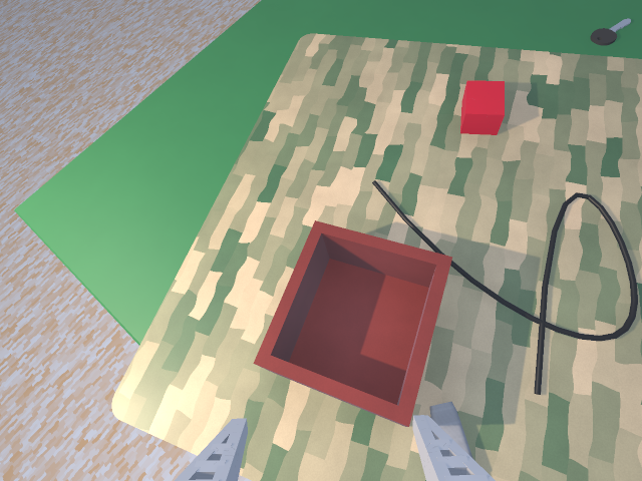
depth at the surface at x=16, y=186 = 1.614m.
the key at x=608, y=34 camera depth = 0.344m.
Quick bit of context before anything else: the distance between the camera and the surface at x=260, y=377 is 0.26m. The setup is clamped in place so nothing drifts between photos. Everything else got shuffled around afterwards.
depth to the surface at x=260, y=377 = 0.26m.
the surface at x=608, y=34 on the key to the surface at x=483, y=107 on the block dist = 0.169m.
